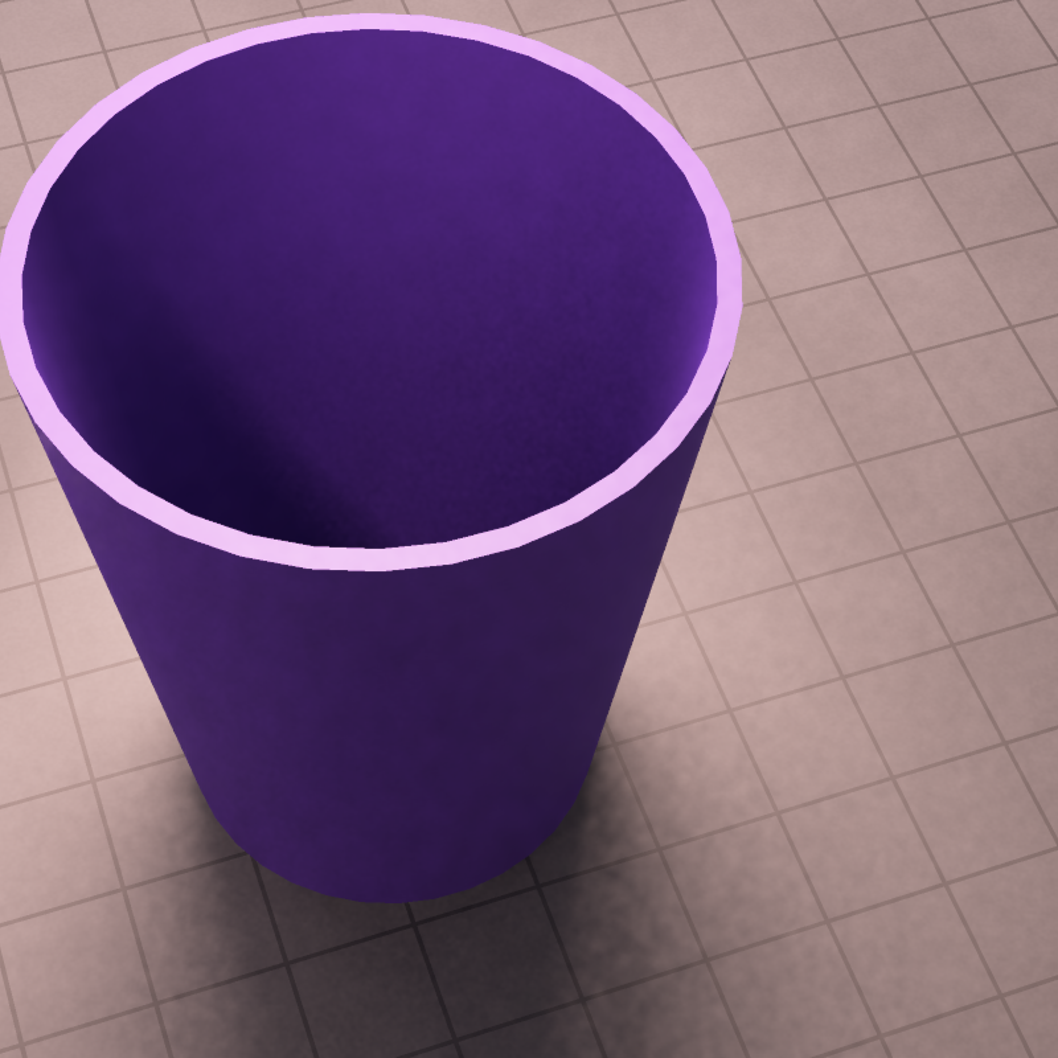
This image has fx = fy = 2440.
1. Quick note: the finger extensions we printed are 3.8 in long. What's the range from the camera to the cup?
That's 14.2 in.
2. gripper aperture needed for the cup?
3.3 in wide.
